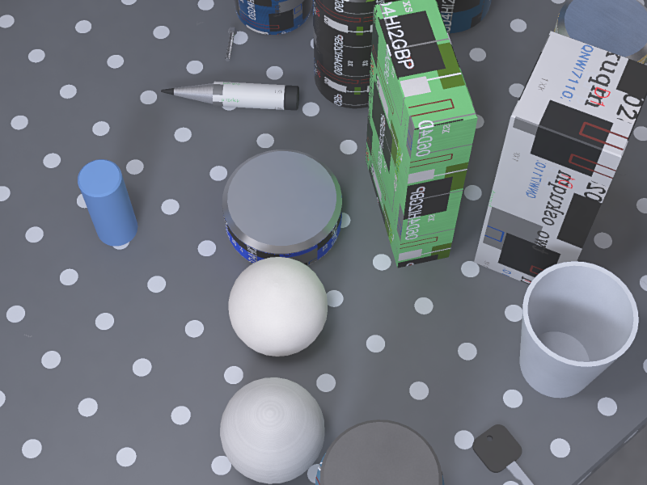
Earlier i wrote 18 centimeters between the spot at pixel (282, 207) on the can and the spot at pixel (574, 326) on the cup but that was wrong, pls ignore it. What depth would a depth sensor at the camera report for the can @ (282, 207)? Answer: 79.6 centimeters
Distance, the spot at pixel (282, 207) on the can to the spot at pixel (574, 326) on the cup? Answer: 21.7 centimeters
